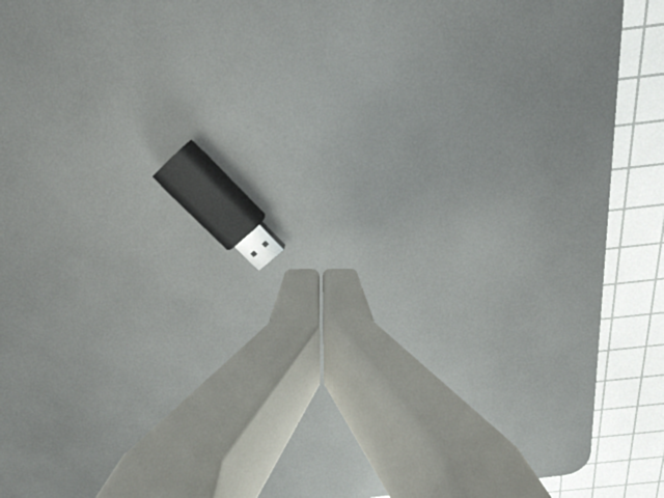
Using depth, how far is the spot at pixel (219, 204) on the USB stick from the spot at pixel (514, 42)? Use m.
Approx. 0.1 m
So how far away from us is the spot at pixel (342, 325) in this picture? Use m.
Approx. 0.1 m
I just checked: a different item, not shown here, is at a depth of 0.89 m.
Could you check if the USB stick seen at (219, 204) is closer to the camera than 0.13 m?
No
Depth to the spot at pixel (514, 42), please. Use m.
Approx. 0.15 m
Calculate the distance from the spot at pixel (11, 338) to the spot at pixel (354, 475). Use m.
Approx. 0.15 m
